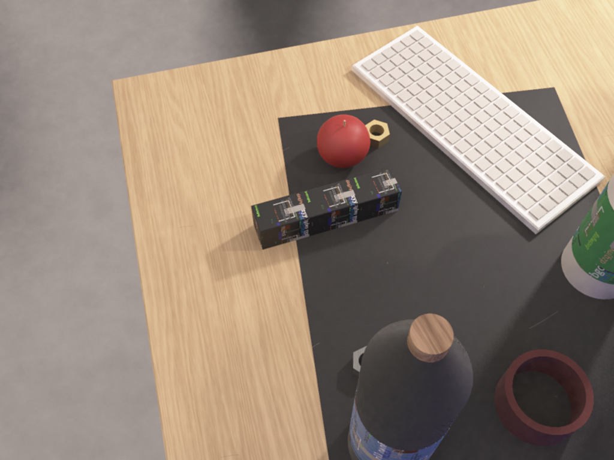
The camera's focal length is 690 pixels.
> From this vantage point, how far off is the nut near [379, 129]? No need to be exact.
95 cm
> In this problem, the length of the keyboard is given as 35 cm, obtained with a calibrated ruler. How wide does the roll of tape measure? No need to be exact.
10 cm
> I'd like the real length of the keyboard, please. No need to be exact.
35 cm
